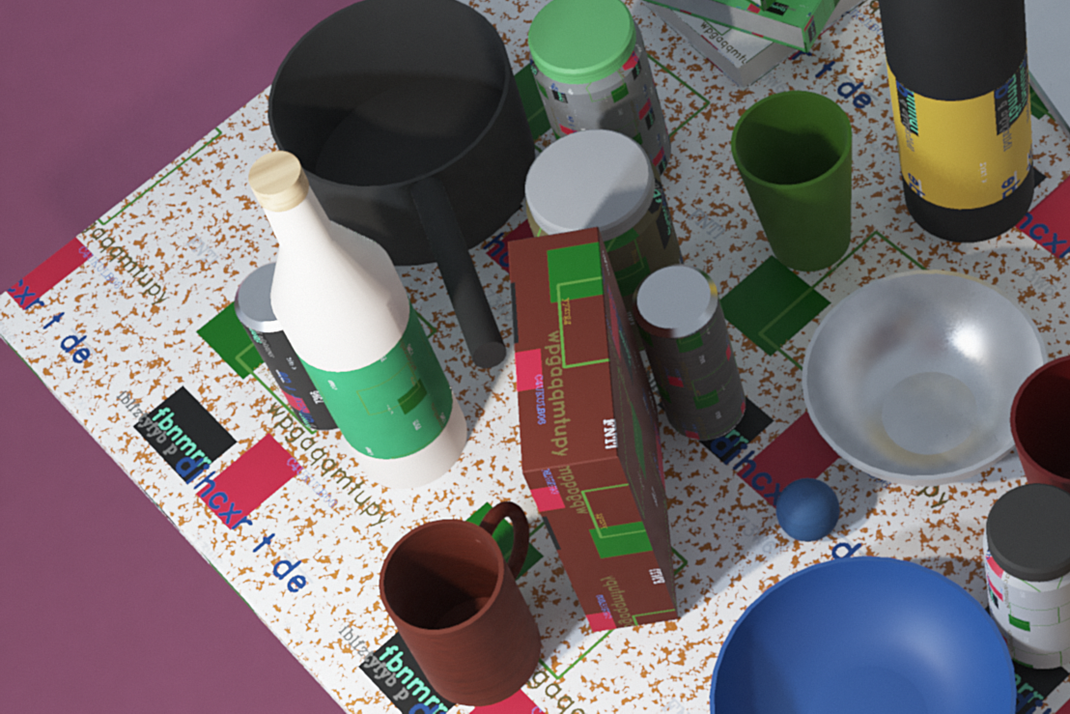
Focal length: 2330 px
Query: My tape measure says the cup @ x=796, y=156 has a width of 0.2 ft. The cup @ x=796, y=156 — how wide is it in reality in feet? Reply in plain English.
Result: The width across the cup @ x=796, y=156 works out to 0.2 ft.
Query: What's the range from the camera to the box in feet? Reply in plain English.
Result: The distance between the lens and the box is 3.6 ft.
